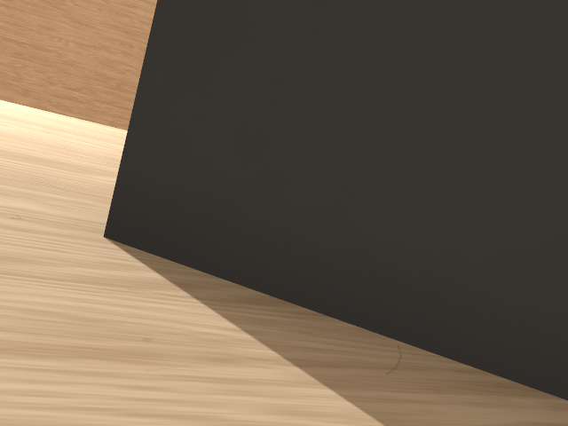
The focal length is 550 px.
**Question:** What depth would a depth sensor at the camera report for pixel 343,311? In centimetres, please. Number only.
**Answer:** 20.6

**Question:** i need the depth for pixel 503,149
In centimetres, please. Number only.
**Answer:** 18.7

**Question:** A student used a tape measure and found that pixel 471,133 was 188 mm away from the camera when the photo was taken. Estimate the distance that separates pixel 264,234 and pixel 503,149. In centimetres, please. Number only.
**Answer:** 9

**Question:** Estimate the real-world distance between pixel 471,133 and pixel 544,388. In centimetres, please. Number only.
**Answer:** 9.4

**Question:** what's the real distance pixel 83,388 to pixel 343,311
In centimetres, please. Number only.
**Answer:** 10.9

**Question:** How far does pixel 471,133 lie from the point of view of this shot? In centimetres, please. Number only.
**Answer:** 18.8

